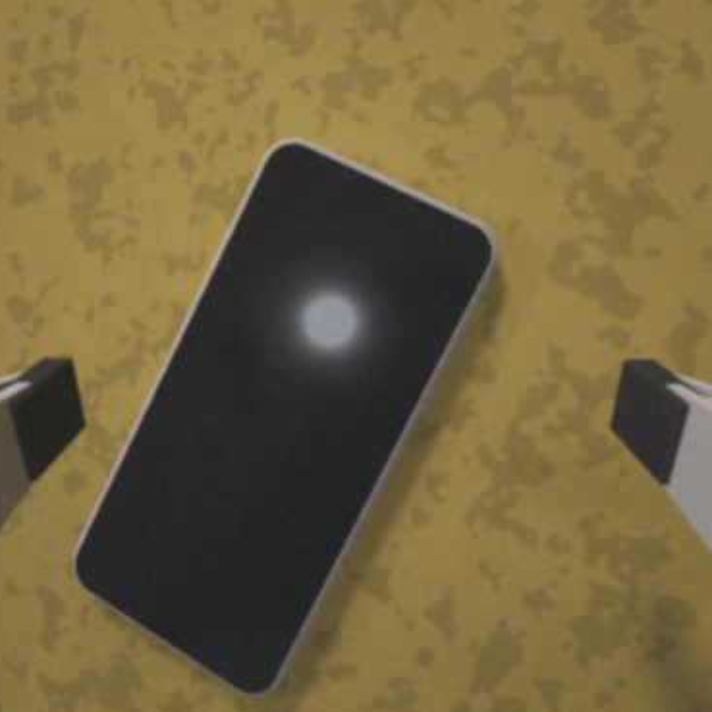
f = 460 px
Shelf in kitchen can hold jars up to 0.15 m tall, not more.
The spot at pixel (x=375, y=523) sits 0.14 m from the camera.
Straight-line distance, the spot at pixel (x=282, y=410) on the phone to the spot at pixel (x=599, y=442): 0.09 m.
